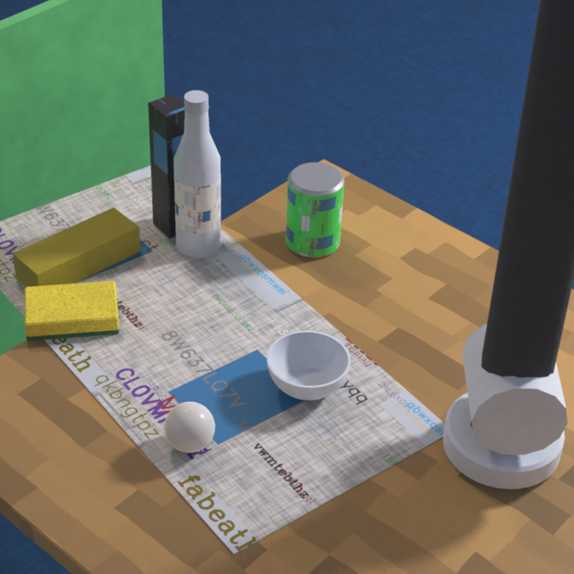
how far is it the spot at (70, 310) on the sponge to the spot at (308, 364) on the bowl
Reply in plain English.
Approximately 1 ft.
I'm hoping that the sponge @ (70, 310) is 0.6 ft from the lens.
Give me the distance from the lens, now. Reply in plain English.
The camera is 5.2 ft from the sponge @ (70, 310).
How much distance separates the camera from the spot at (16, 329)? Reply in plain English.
It's about 7 ft away.
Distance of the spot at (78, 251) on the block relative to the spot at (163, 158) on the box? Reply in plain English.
Roughly 0.5 ft in a straight line.
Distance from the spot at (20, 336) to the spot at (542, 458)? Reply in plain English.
Just about 3.4 ft.
